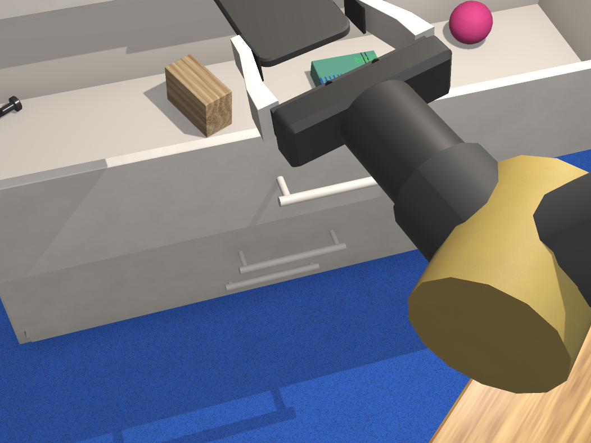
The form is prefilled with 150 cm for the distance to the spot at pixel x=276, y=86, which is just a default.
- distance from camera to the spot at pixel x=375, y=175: 50 cm
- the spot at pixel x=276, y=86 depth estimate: 108 cm
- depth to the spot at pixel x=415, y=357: 144 cm
